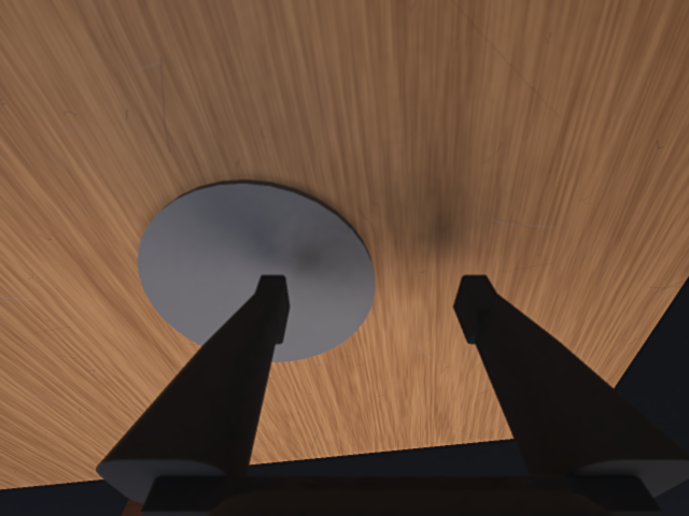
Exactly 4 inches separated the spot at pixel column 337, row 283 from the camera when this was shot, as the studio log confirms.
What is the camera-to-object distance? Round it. 4 inches
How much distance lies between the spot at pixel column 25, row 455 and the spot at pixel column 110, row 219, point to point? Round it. 7 inches
